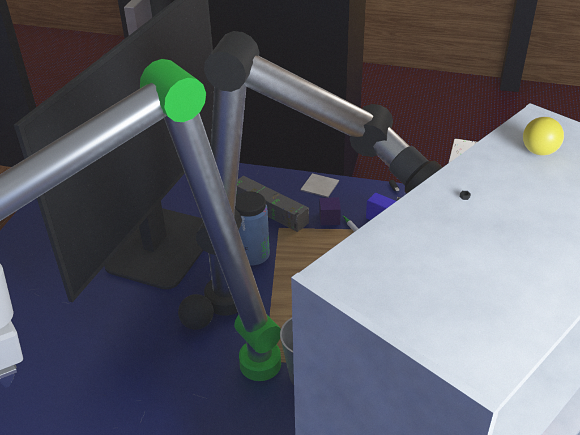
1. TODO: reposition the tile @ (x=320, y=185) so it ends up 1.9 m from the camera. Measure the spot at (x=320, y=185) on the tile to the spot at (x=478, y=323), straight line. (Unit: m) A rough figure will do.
1.08 m
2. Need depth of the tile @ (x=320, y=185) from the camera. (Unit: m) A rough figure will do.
1.67 m
